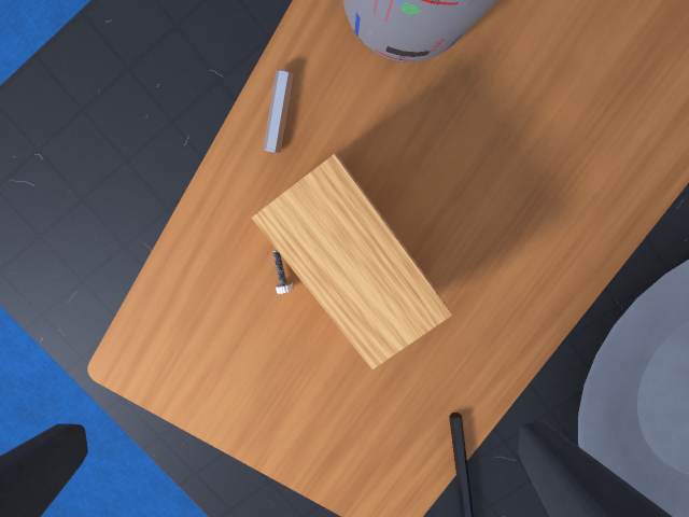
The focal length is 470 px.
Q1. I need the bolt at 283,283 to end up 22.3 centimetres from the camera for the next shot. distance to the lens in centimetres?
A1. Around 25.6 centimetres.

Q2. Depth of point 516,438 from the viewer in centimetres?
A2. Around 28.4 centimetres.

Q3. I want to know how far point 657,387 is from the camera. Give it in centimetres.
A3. Around 27.1 centimetres.

